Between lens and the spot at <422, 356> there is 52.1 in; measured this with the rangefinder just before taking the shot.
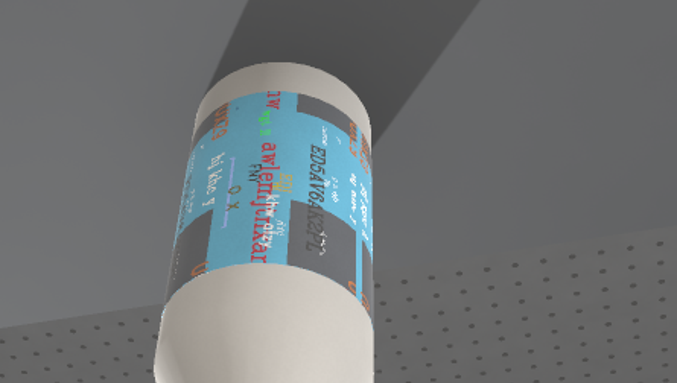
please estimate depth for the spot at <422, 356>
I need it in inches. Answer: 52.1 in
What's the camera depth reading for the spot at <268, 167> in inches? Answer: 9.1 in
